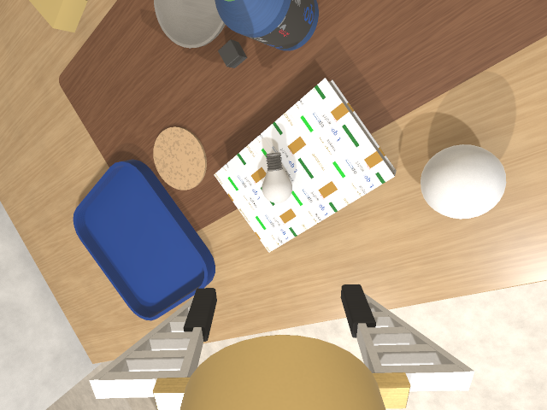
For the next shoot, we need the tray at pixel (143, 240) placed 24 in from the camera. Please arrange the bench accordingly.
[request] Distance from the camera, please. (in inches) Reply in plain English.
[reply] Looks like 20.3 in.
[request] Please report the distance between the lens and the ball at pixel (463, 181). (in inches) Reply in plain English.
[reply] About 10.2 in.
